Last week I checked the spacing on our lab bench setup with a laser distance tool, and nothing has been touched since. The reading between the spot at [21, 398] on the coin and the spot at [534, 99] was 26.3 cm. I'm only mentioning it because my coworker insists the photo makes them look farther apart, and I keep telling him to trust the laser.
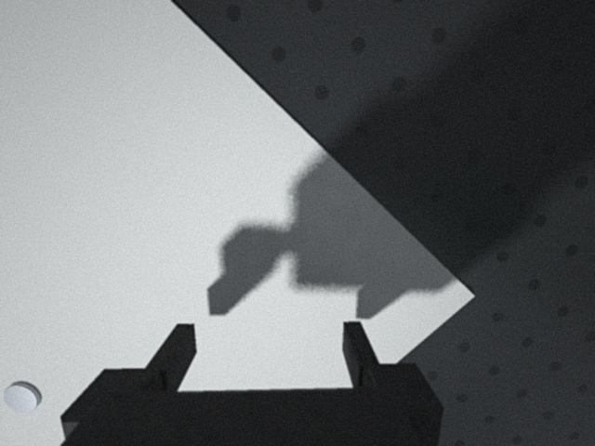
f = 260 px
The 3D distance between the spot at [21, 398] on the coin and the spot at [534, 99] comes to 26.3 cm.
